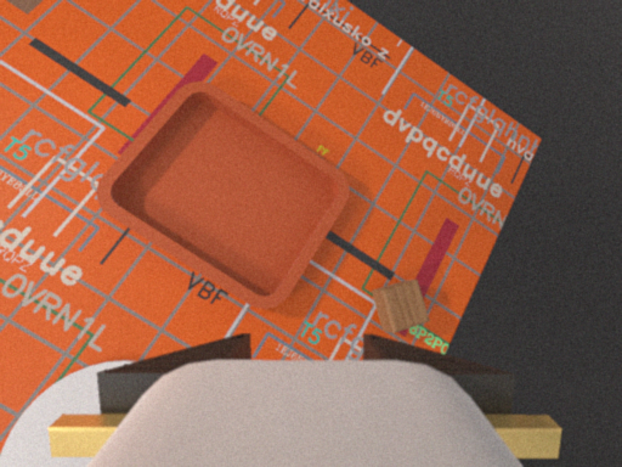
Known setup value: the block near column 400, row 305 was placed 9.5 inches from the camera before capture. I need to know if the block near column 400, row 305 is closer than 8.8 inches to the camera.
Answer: No.
